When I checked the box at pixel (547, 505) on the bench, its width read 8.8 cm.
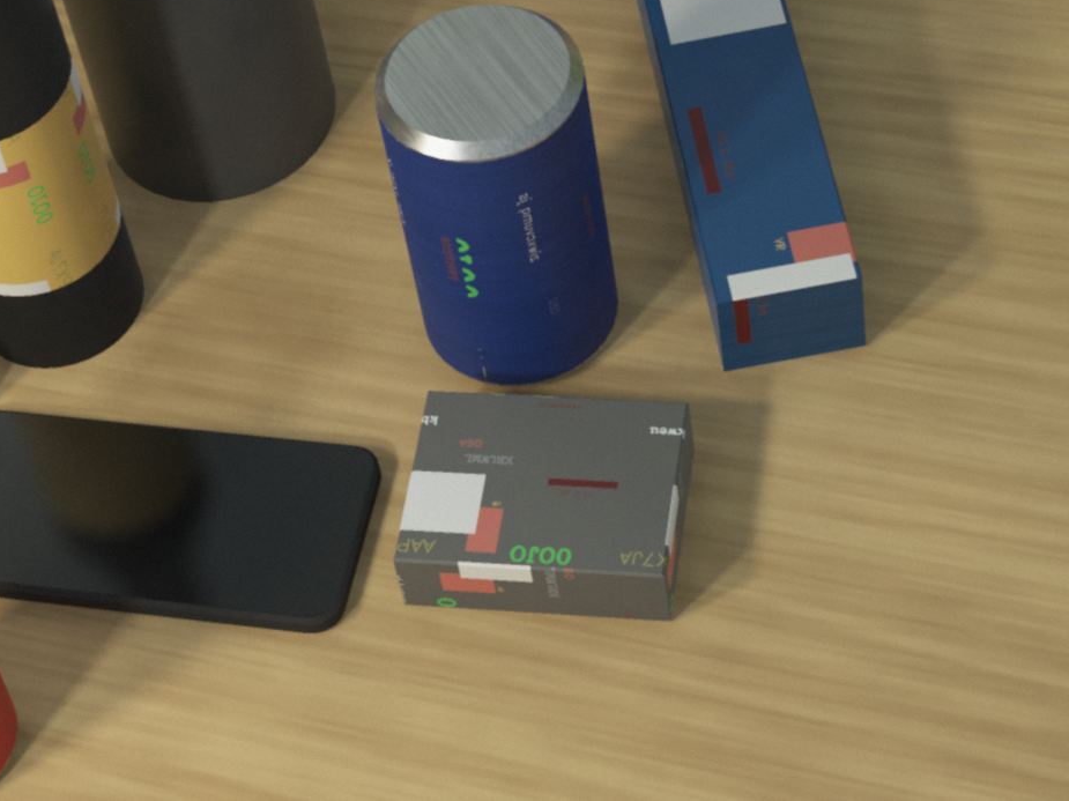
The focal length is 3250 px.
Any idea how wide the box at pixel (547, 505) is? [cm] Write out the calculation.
Real span ≈ 8.8 cm (as stated)
There's nothing to calculate: the width is 8.8 cm.
